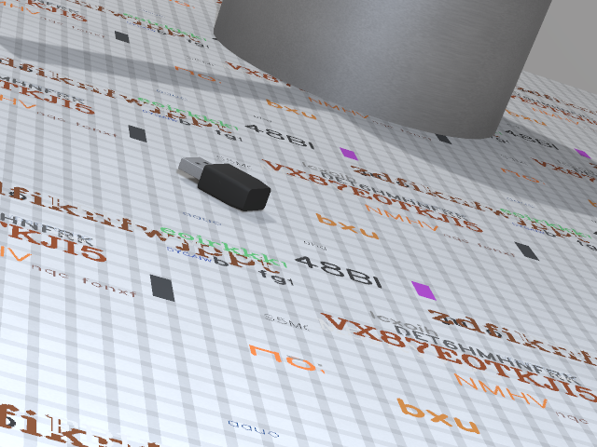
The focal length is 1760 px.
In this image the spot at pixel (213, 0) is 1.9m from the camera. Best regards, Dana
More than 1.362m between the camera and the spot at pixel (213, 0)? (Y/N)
Y

